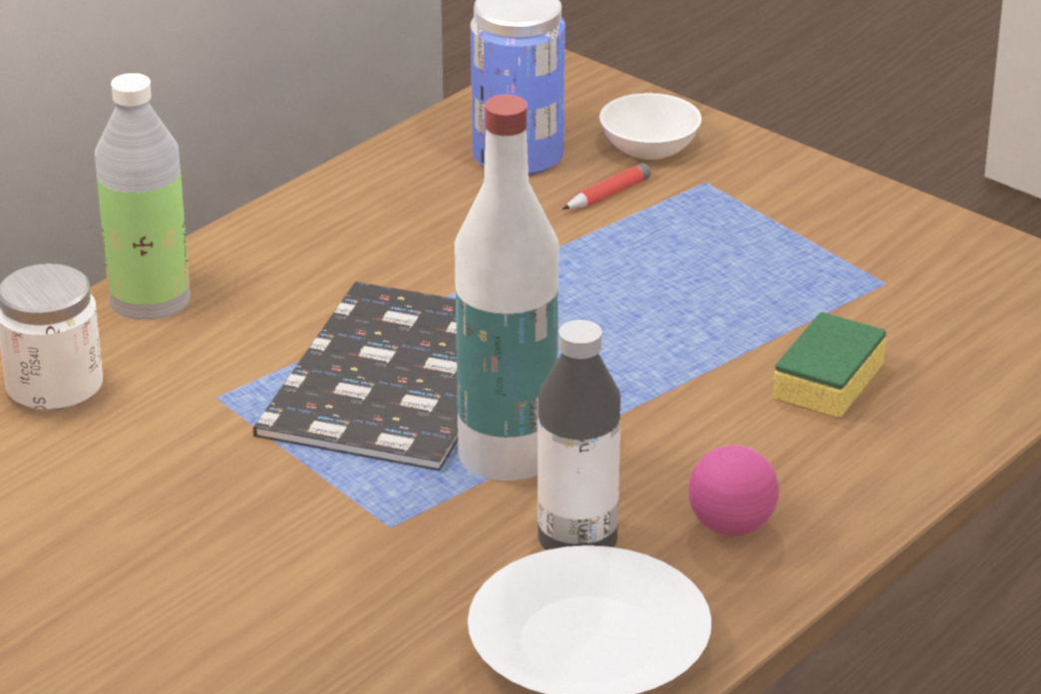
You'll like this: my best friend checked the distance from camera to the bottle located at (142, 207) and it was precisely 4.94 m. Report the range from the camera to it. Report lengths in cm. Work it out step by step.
Depth ~ 494.0 cm (your figure)
There's nothing to calculate: the depth is 494.0 cm.
